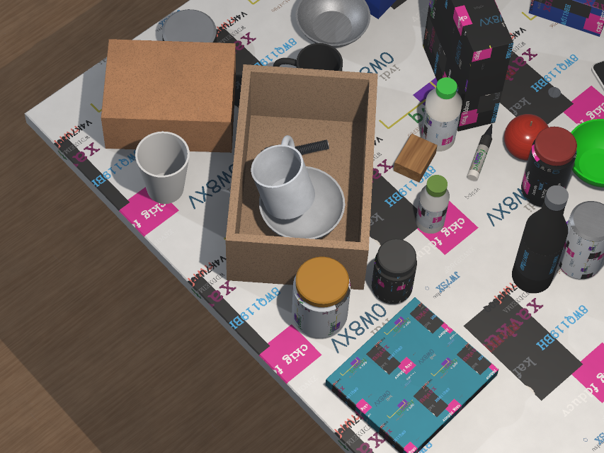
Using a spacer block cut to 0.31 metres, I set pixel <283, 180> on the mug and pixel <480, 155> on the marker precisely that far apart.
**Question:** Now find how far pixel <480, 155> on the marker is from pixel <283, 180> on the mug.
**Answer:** 0.31 metres

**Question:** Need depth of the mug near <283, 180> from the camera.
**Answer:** 2.48 metres

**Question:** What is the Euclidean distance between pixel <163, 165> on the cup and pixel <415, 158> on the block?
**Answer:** 0.38 metres

